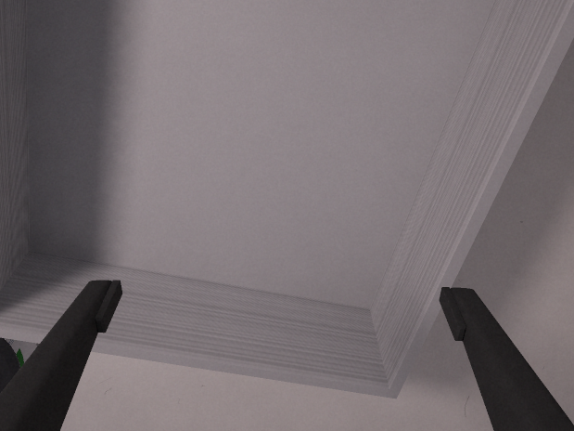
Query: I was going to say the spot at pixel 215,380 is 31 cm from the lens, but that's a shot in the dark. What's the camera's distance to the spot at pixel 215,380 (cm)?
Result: 37.3 cm
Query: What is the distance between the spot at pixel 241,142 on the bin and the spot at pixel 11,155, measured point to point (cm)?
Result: 11.6 cm
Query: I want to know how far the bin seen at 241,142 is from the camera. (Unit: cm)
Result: 27.7 cm
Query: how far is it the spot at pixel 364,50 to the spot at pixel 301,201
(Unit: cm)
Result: 9 cm
